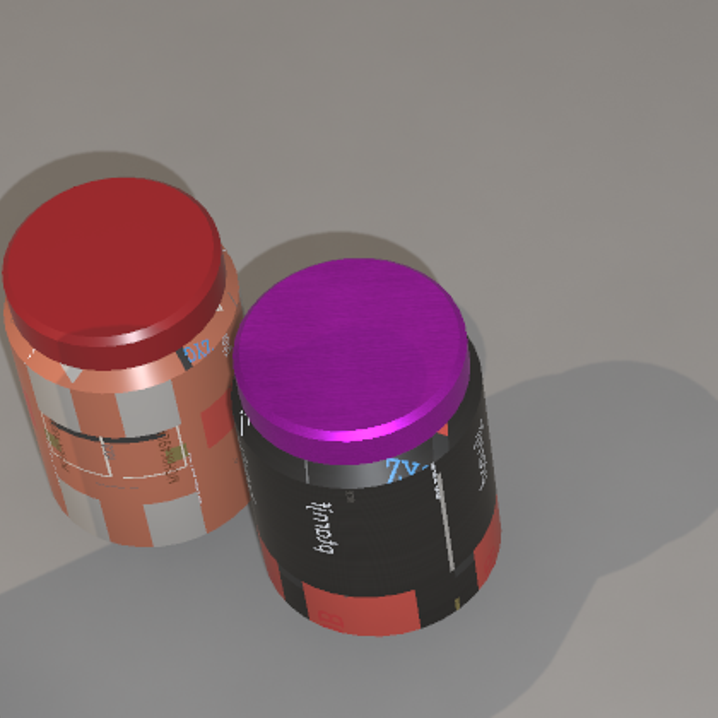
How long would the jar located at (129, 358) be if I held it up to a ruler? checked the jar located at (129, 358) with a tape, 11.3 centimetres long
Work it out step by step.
True size ≈ 11.3 cm (from the question)
There's nothing to calculate: the length is 11.3 cm.
